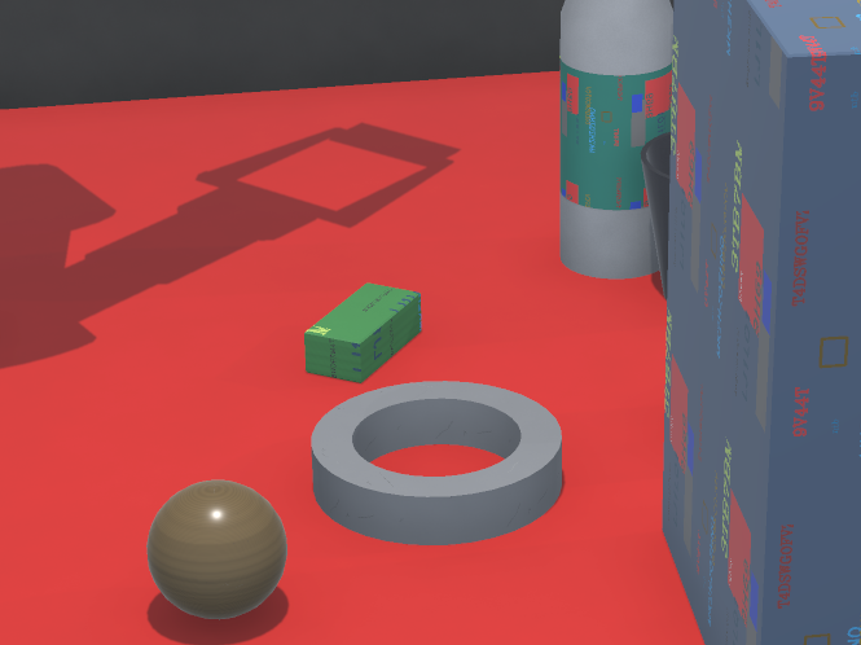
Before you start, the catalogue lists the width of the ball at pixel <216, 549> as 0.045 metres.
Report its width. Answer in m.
0.045
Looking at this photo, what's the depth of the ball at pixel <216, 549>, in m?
0.789
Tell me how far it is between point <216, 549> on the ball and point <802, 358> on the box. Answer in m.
0.222
